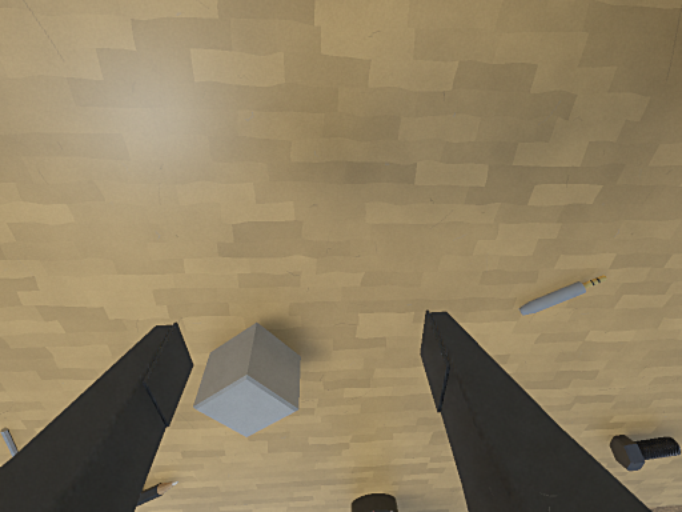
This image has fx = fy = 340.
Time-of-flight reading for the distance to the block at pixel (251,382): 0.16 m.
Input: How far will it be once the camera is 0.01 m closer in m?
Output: That would be 0.15 m.
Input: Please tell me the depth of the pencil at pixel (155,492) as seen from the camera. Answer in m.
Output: The camera is 0.269 m from the pencil at pixel (155,492).
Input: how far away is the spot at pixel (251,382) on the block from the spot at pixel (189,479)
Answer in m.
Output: It comes to 0.186 m.
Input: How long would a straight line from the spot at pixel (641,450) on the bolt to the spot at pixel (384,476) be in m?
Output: Straight line: 0.207 m.
